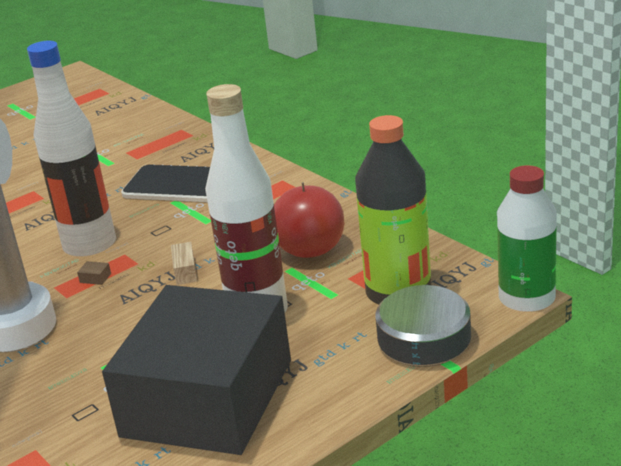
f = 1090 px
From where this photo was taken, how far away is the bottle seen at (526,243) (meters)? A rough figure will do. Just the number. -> 0.98
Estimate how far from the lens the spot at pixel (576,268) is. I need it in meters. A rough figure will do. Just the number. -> 2.42
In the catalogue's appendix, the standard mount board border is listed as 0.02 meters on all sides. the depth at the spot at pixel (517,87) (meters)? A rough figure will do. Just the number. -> 3.27
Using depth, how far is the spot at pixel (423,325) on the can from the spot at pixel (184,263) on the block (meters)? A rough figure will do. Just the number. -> 0.28
